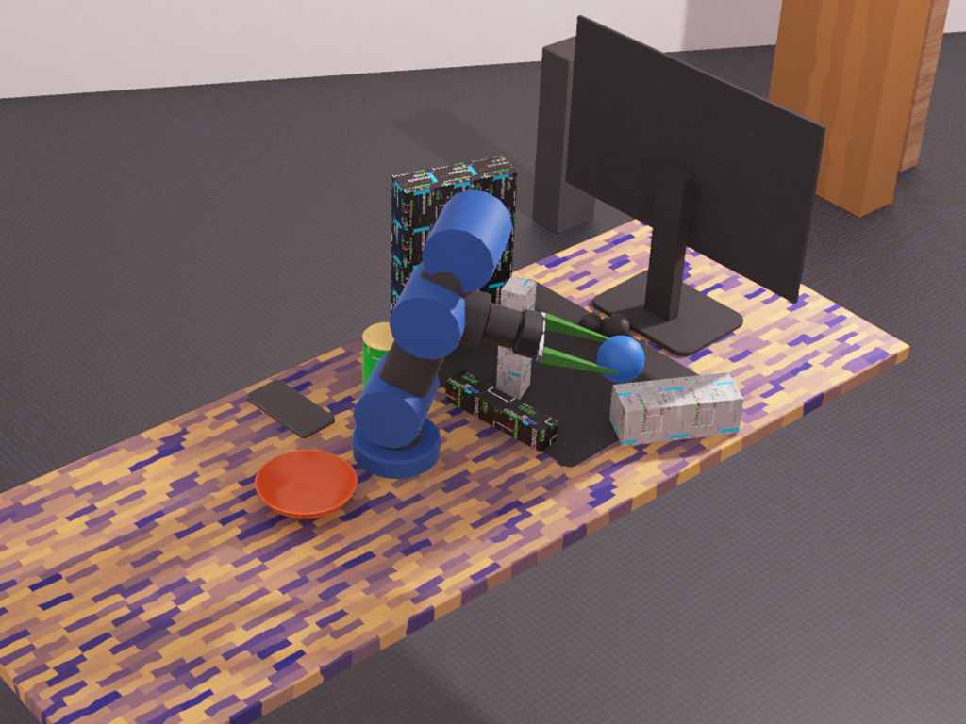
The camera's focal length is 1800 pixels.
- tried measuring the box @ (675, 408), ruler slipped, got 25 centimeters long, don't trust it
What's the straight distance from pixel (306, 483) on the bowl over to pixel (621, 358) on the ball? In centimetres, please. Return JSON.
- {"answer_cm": 51}
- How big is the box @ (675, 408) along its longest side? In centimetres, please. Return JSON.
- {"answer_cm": 20}
